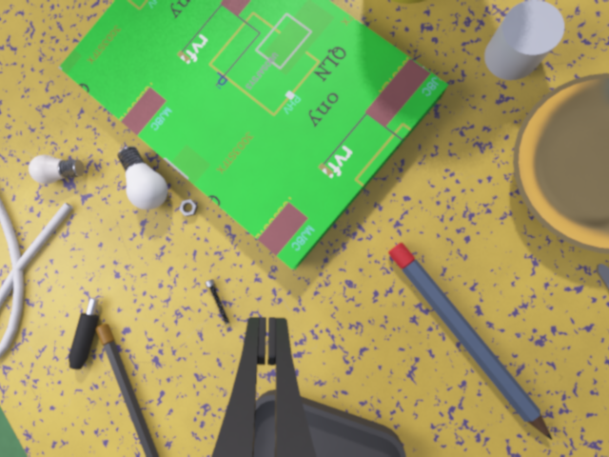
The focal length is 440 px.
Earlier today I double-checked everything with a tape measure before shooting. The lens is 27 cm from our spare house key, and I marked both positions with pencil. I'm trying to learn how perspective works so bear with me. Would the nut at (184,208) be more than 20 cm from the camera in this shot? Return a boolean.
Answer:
true
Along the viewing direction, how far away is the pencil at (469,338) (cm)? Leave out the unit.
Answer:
25.4
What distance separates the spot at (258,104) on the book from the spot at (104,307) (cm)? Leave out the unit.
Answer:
16.5
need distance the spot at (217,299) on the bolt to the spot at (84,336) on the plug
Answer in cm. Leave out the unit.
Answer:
8.8
